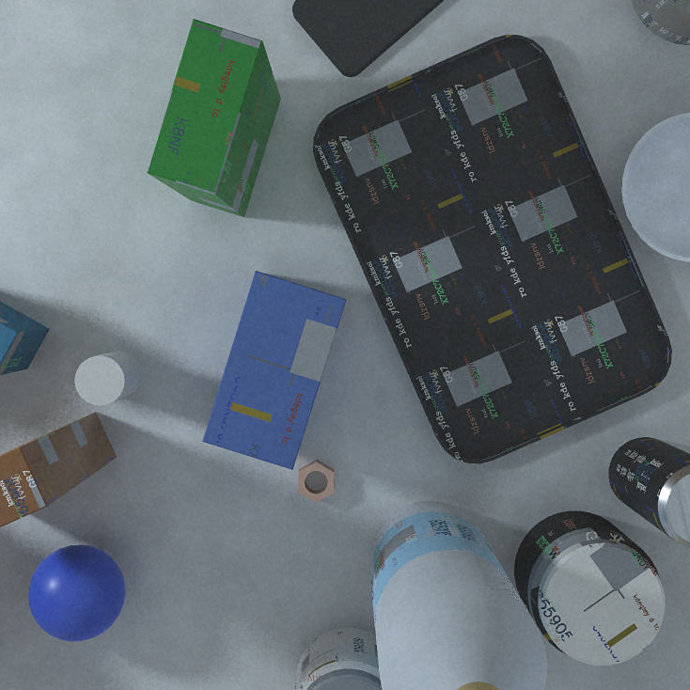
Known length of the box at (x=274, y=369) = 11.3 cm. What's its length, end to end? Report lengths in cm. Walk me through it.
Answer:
Actual size = 11.3 cm, as given
Answer: 11.3 cm
